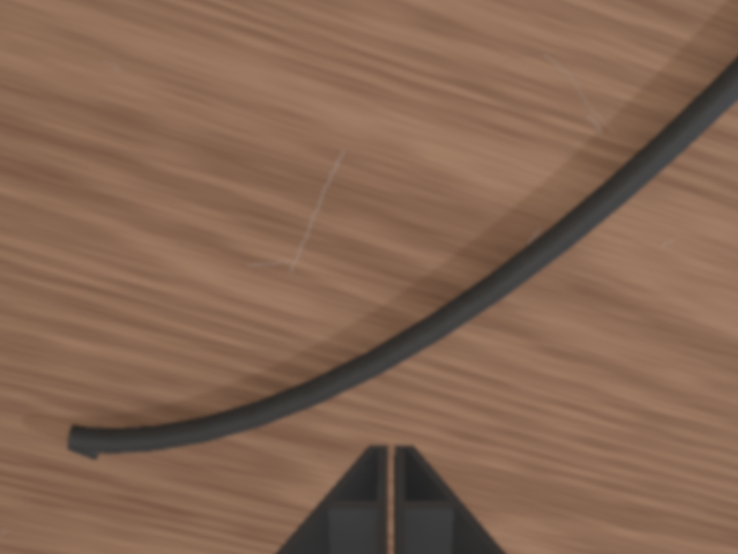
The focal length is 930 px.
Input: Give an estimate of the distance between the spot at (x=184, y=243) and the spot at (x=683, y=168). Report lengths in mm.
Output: 116 millimetres
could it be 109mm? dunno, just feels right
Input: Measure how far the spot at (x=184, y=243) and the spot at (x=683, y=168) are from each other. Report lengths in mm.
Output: 116 millimetres
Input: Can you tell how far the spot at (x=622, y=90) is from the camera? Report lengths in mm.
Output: 201 millimetres
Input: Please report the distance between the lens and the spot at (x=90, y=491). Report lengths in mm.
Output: 257 millimetres
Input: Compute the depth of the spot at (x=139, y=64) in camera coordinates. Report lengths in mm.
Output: 199 millimetres
